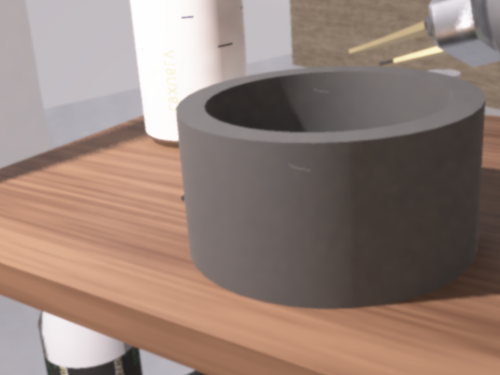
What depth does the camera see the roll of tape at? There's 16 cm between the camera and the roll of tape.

The depth is 16 cm.

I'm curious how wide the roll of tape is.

7.5 cm

